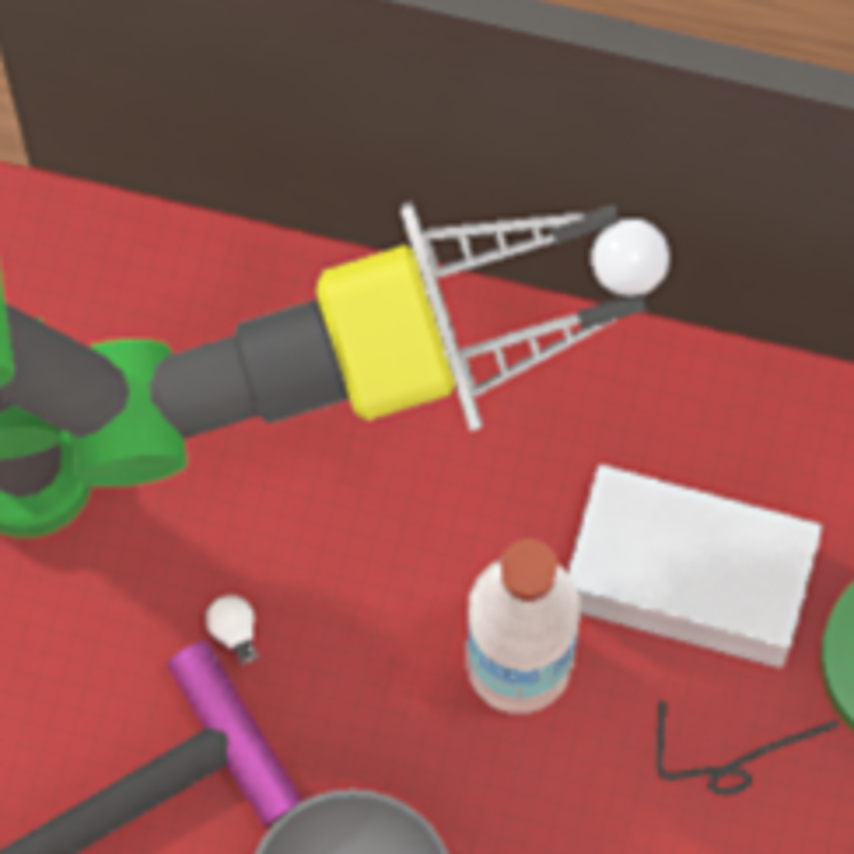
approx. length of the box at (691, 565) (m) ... 0.13
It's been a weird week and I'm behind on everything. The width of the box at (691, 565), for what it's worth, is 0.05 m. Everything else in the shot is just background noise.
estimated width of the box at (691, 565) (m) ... 0.05
